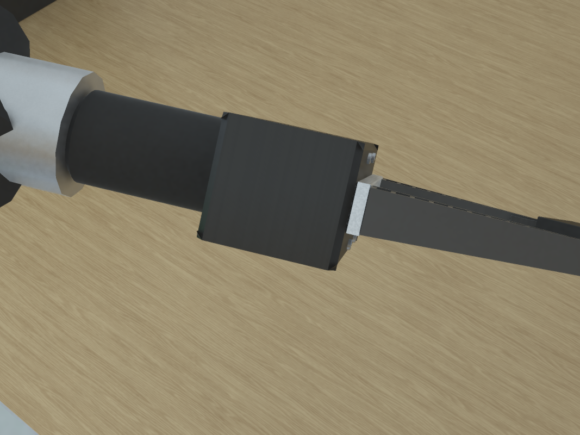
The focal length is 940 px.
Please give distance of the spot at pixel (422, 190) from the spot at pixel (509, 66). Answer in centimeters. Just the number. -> 189.6
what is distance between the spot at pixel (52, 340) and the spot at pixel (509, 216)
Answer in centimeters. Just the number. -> 142.7
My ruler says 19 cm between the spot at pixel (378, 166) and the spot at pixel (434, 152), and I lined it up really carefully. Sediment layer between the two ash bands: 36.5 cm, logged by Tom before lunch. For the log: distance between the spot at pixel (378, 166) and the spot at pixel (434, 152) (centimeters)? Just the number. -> 19
